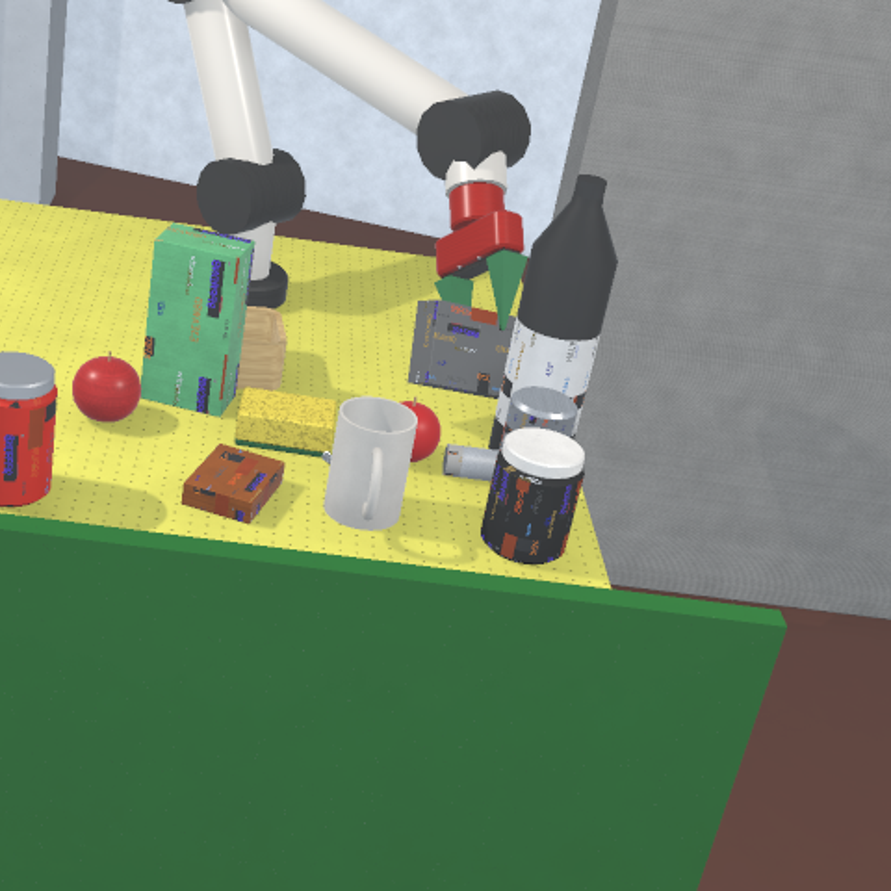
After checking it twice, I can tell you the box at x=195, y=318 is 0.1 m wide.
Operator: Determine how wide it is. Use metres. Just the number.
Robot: 0.1
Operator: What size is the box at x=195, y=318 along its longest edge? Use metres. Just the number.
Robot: 0.19
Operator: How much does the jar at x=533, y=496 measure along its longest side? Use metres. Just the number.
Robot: 0.13
